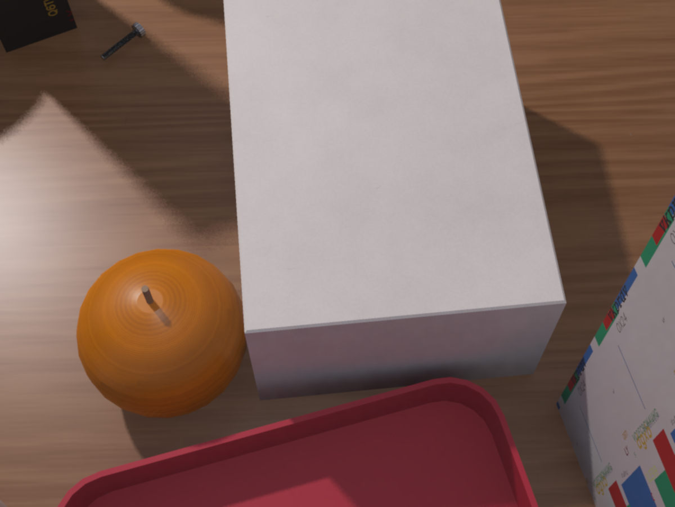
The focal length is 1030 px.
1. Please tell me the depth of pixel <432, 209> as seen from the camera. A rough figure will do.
Approx. 36 cm
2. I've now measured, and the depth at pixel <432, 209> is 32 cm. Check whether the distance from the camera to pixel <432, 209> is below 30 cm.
No
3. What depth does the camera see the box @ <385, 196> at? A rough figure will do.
Approx. 32 cm
